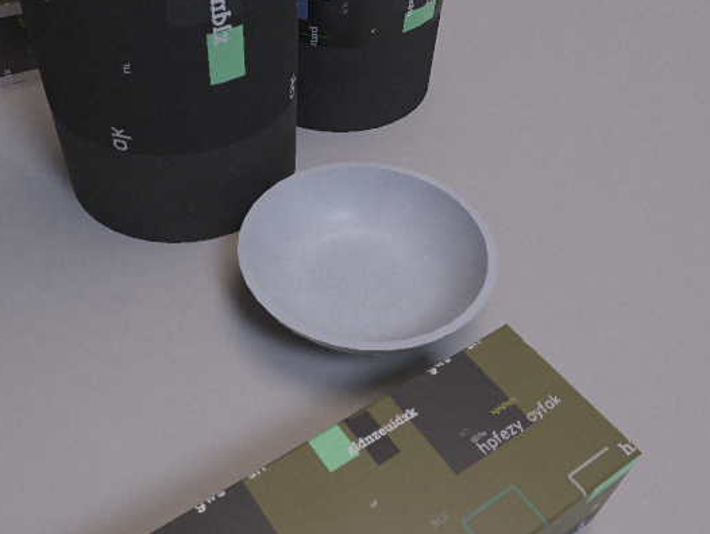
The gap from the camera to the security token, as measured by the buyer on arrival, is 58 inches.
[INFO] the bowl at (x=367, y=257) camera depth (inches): 10
